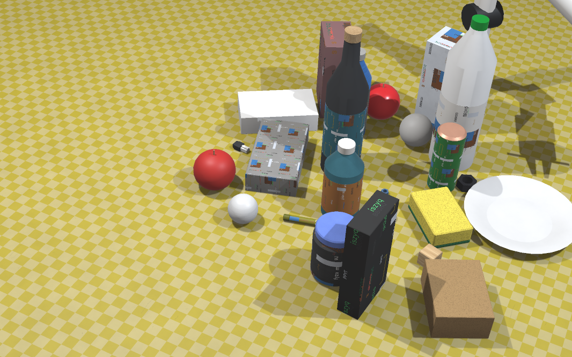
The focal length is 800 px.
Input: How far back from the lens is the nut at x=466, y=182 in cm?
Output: 151.9 cm.
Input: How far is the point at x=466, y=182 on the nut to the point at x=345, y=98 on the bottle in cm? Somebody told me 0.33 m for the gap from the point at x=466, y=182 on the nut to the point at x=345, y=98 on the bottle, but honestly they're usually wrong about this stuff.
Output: 30.6 cm.
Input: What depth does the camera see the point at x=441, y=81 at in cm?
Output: 155.7 cm.
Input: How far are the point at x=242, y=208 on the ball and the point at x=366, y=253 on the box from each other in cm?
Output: 29.7 cm.
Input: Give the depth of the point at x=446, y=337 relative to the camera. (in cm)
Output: 123.8 cm.
